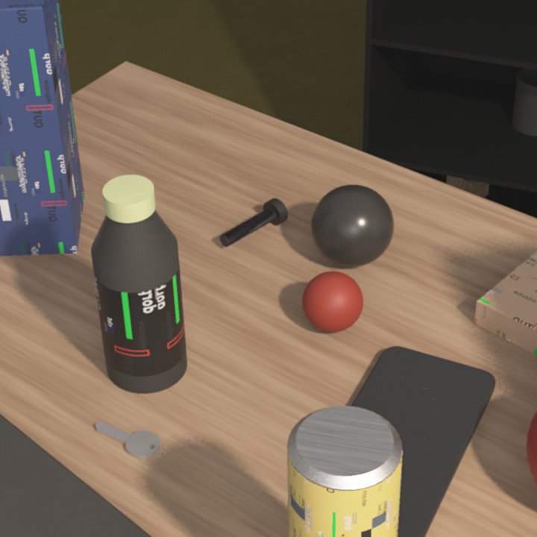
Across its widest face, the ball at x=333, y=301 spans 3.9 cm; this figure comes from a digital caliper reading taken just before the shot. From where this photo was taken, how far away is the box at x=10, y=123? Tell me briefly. 89.6 cm.
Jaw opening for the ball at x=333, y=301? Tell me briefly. From what you told me, 3.9 cm.
